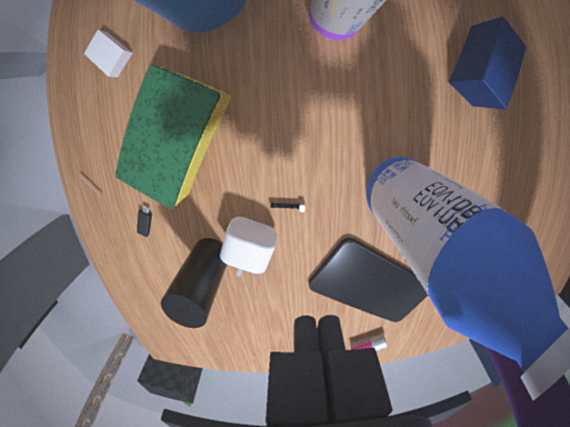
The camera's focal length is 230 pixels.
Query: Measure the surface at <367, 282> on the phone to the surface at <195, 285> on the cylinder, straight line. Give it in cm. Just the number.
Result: 17.9
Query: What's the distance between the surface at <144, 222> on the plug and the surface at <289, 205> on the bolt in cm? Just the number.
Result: 15.5
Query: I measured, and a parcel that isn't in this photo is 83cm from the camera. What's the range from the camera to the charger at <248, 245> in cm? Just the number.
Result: 18.5
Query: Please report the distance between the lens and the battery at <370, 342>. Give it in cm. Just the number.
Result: 27.9
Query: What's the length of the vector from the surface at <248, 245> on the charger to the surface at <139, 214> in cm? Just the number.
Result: 13
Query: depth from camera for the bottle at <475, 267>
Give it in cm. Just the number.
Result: 7
